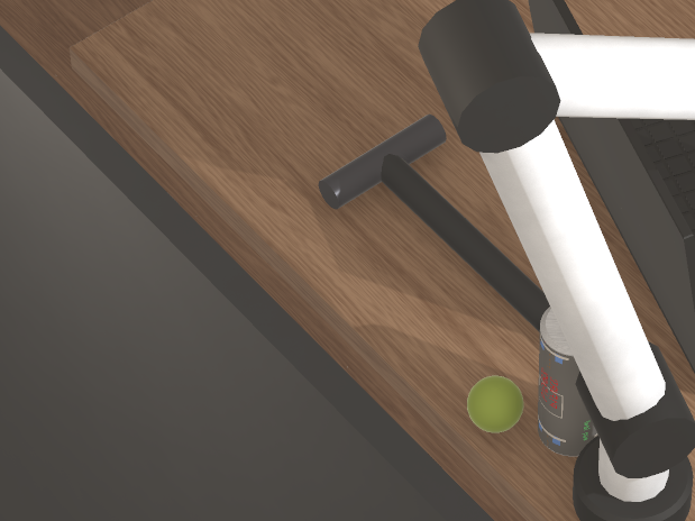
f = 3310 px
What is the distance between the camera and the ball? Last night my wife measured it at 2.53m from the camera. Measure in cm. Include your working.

Distance ~ 253.0 cm (your figure)
So the depth is 253.0 cm.
